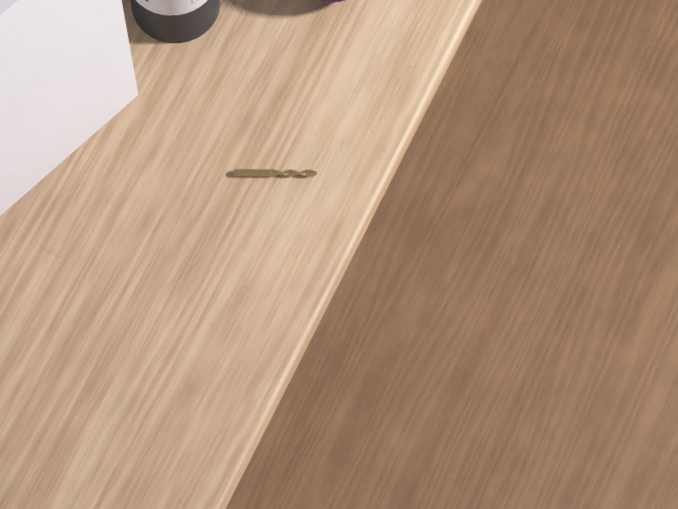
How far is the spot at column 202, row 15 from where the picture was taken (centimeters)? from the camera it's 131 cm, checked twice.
131 cm.
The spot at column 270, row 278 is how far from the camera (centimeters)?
127.2 cm.
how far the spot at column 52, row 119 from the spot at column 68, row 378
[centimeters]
16.3 cm.
